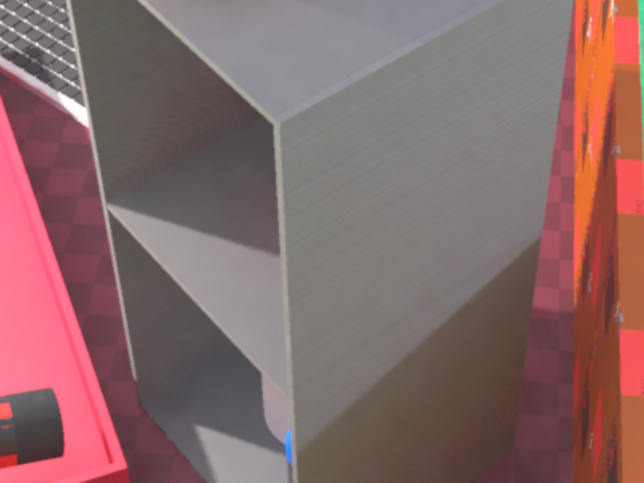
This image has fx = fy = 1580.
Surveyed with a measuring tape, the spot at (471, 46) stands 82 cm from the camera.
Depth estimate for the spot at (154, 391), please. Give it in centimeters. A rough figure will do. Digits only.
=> 121
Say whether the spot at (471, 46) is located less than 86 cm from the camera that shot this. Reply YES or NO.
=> YES
